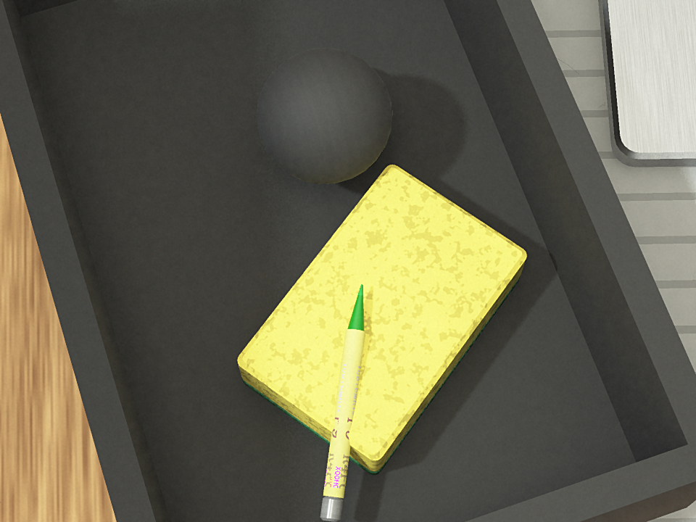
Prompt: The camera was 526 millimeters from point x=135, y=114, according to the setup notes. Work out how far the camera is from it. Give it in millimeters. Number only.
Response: 526

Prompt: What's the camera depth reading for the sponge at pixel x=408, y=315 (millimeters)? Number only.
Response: 471

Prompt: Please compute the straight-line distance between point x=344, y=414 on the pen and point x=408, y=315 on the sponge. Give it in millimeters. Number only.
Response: 40

